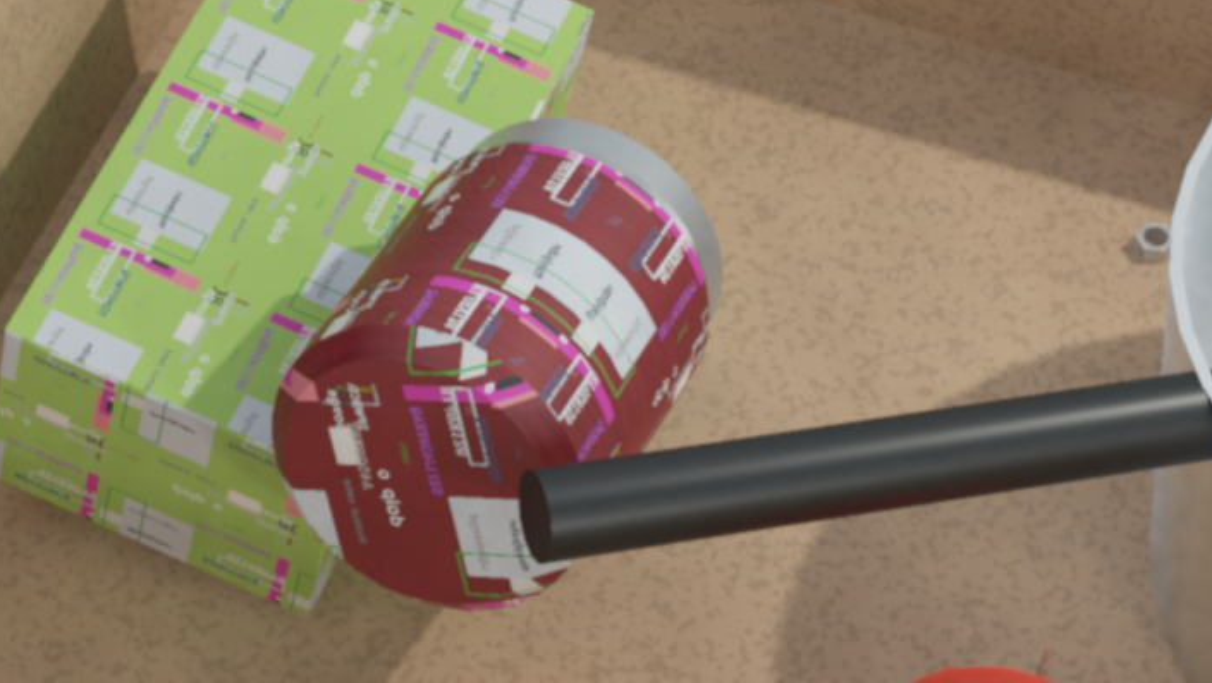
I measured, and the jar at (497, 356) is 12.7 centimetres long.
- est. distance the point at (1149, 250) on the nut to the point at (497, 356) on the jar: 26.3 centimetres
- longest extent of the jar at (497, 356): 12.7 centimetres
